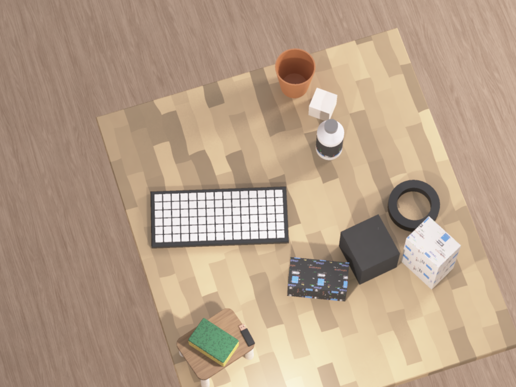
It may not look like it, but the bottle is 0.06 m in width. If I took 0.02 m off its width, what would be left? It works out to 0.04 m.
